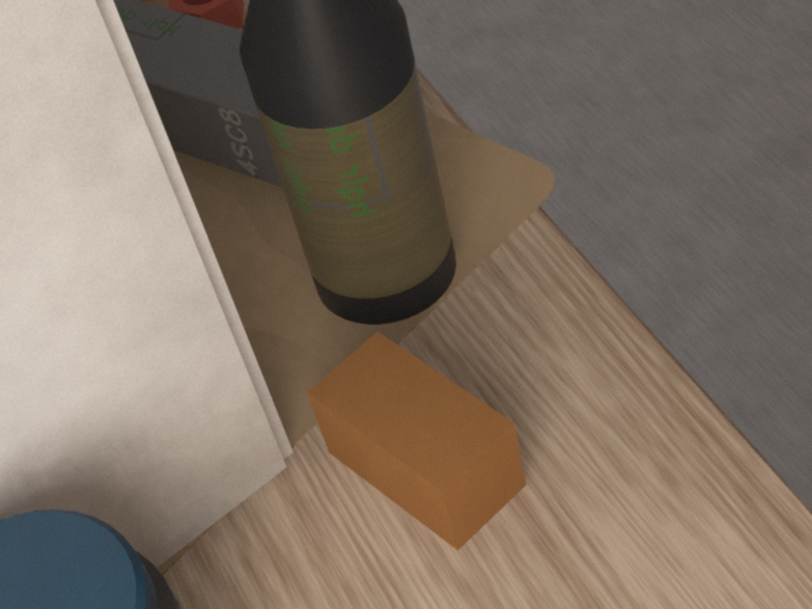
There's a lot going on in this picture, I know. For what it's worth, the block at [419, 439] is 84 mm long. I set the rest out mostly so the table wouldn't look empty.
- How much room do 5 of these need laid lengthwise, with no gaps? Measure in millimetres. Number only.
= 420
